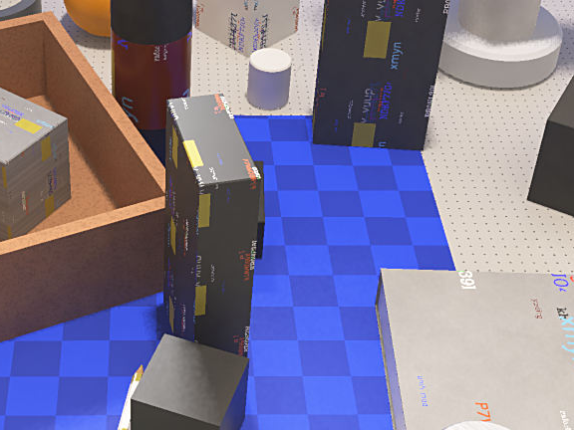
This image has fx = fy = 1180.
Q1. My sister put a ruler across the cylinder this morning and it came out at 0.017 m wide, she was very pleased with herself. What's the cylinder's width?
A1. 0.017 m wide.

